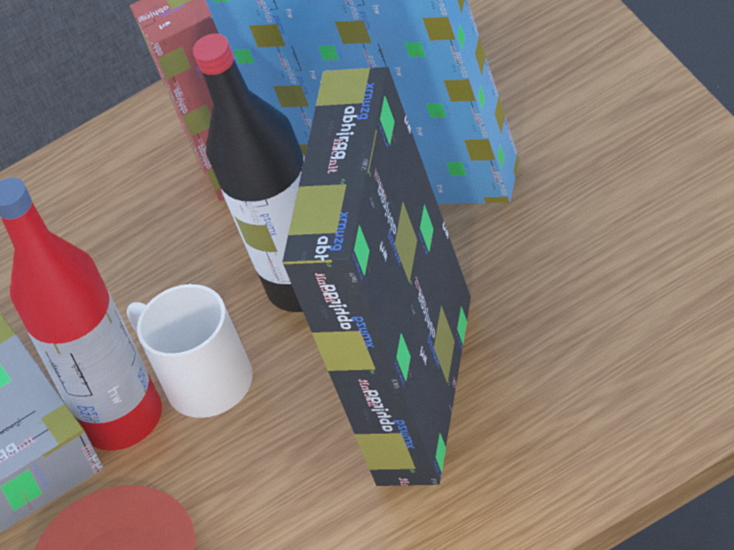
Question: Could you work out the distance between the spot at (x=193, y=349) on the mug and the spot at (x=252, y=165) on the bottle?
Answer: About 0.16 meters

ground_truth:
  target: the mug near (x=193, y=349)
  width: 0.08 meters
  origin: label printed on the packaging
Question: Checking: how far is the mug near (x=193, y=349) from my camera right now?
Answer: About 2.78 meters

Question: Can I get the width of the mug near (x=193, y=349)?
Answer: 0.08 meters

